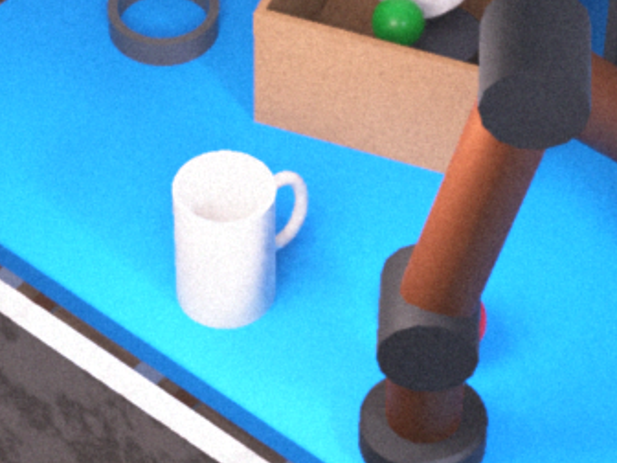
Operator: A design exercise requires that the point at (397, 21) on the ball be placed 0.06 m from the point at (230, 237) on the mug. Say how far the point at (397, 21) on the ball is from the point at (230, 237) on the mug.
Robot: From the point at (397, 21) on the ball to the point at (230, 237) on the mug it is 0.29 m.
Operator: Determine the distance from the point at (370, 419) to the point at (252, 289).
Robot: Straight-line distance, the point at (370, 419) to the point at (252, 289): 0.15 m.
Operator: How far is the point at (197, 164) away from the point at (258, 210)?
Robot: Measured point to point, the point at (197, 164) and the point at (258, 210) are 0.06 m apart.
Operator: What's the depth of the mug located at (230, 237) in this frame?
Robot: Seen from the camera, the mug located at (230, 237) lies at a depth of 2.34 m.
